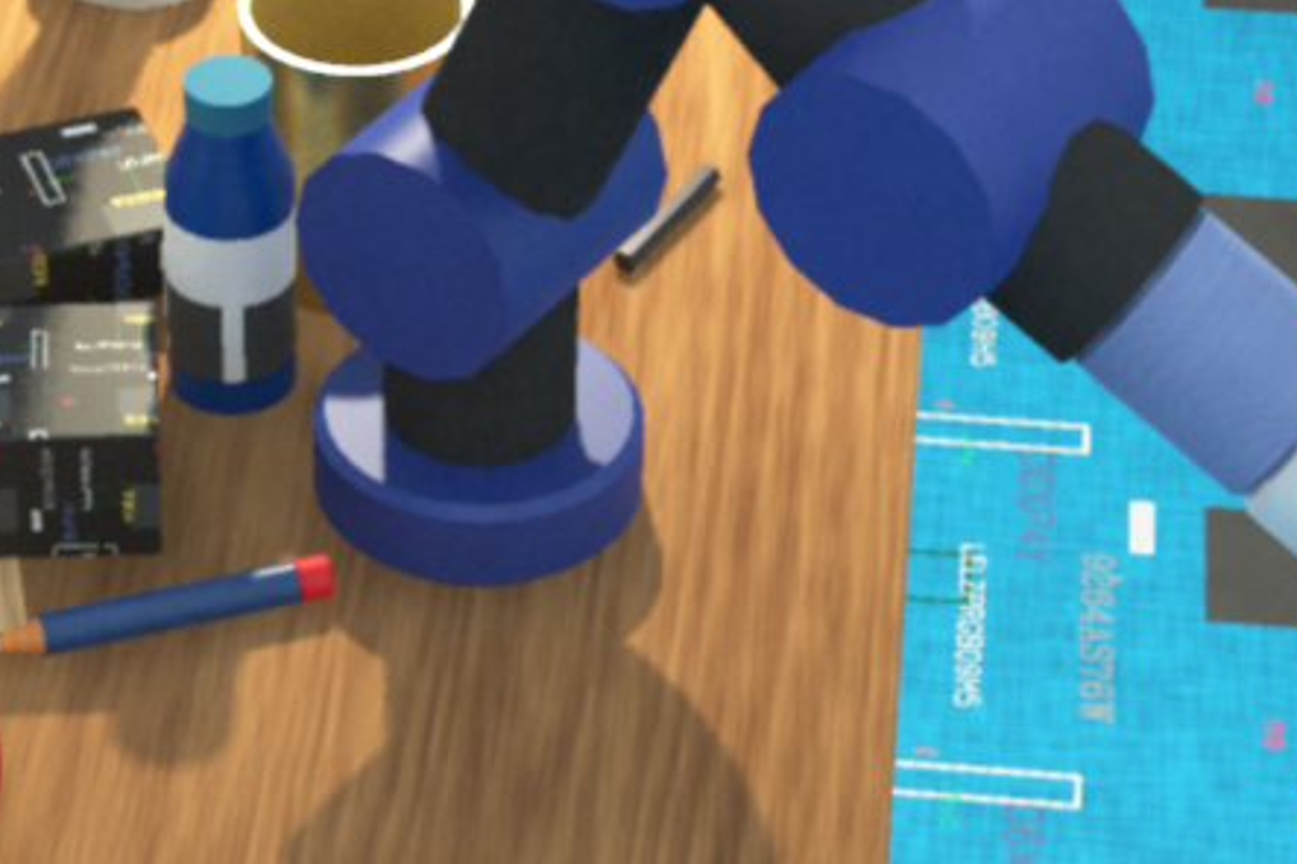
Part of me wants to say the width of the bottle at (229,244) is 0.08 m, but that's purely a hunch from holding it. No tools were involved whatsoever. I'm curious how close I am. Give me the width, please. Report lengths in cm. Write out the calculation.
Depth ≈ 199.1 cm
Endpoints: (165, 235), (294, 235)
Size in pixels = 294 − 165 = 129 px
Focal length ≈ 5840 px
Physical size = depth × size in pixels / focal length = 199.1 × 129 / 5840 = 4.4 cm
